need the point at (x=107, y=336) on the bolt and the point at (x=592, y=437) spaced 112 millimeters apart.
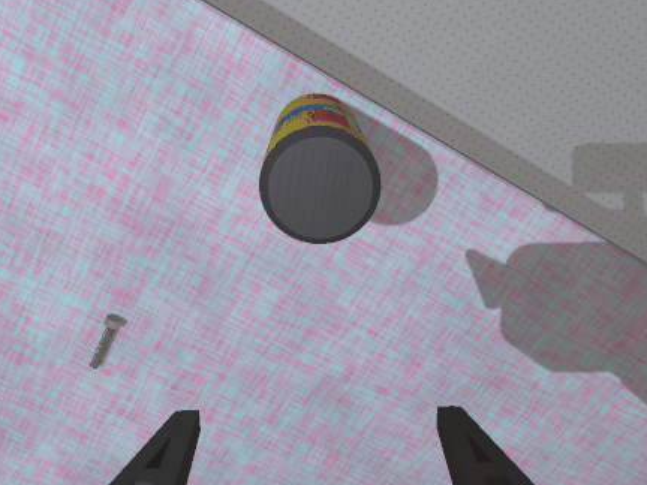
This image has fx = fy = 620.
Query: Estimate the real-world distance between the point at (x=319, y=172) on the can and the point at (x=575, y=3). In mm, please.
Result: 1146
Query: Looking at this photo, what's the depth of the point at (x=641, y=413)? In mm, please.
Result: 466
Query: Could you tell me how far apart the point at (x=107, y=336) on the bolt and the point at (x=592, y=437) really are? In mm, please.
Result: 364
